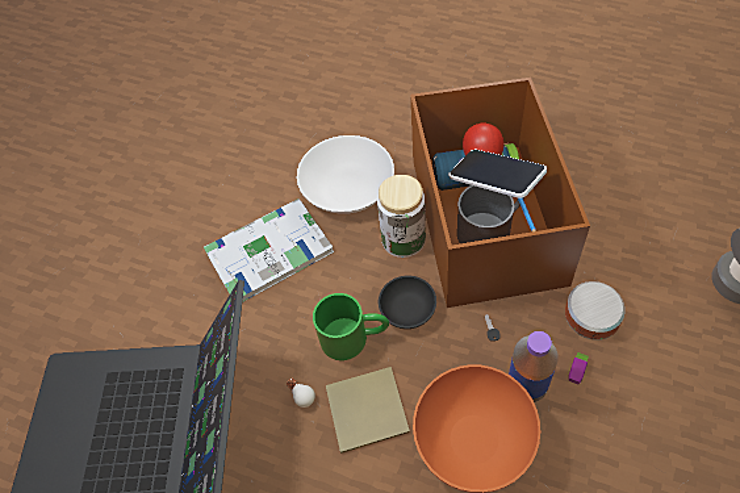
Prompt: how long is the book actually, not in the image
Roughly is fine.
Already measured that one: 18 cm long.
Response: 18 cm.

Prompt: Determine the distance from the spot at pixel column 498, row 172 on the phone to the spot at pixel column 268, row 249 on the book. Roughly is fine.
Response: About 40 cm.

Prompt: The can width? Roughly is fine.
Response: About 8 cm.

